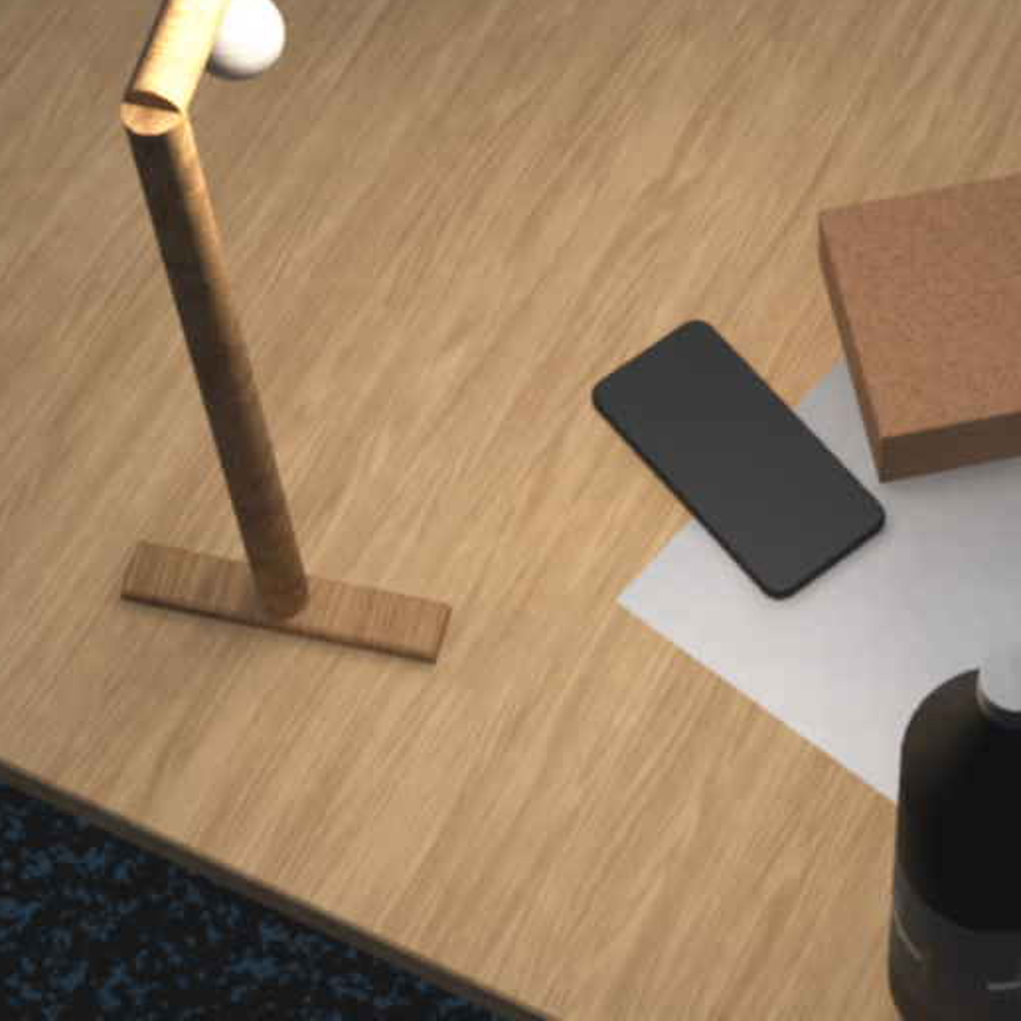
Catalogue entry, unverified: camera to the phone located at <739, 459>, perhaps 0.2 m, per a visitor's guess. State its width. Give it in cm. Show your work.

Depth ≈ 174.5 cm
Endpoints: (685, 506), (790, 410)
Apparent span = sqrt((790 - 685)^2 + (506 - 410)^2) = 142 px
Focal length ≈ 3430 px
Physical span = depth * apparent span / focal length = 174.5 * 142 / 3430 = 7.2 cm
